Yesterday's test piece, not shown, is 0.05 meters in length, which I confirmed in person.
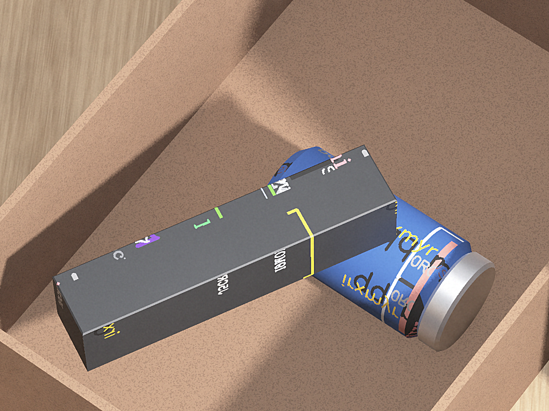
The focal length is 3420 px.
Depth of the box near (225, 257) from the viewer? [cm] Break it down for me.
True size ≈ 19.0 cm
Endpoints: (64, 326), (389, 187)
Apparent size = √((389 - 64)² + (326 - 187)²) = 353 px
Depth = focal length × true size / apparent size = 3420 × 19.0 / 353 = 184.1 cm
